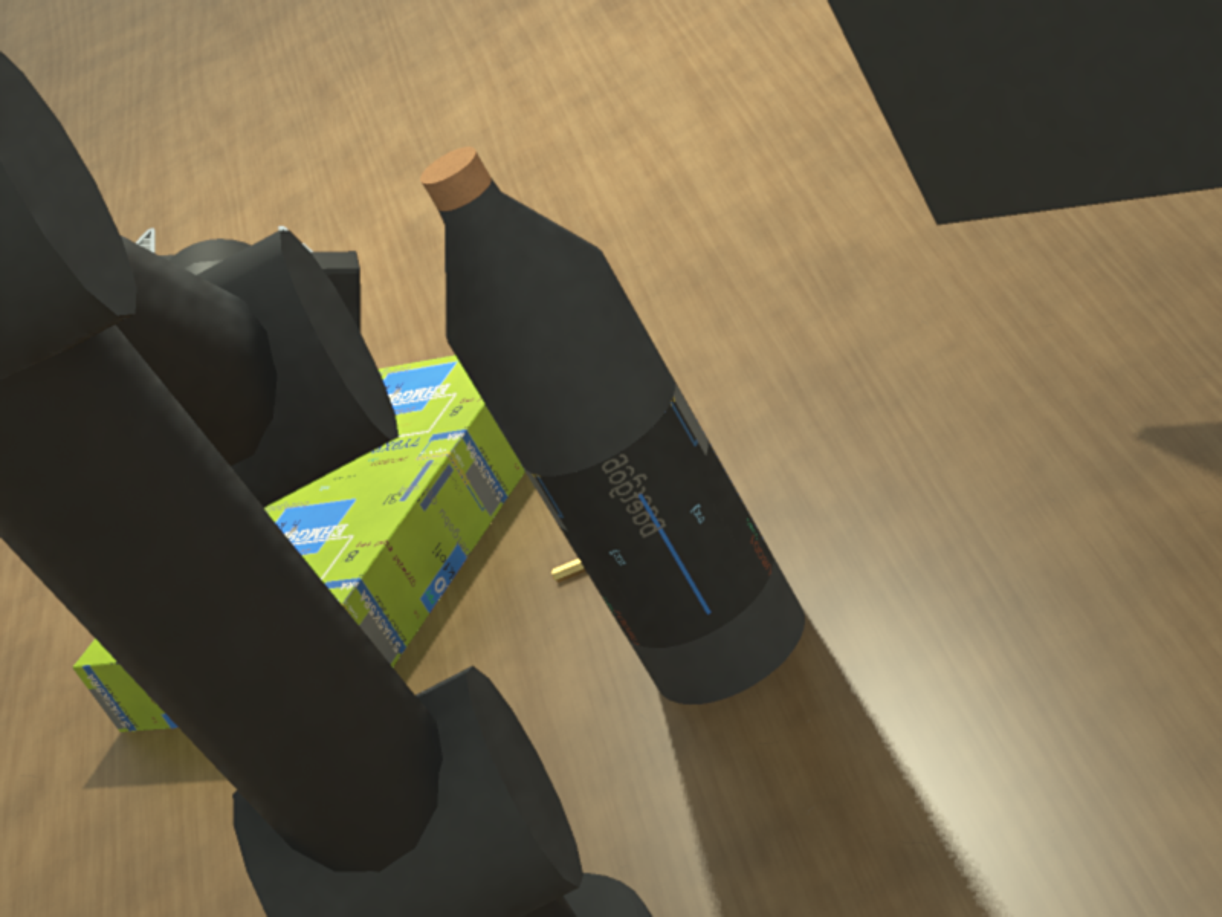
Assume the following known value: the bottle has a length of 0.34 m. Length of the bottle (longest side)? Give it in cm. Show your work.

Actual size = 34.0 cm, as given
No estimate is needed, so the answer is 34.0 cm.
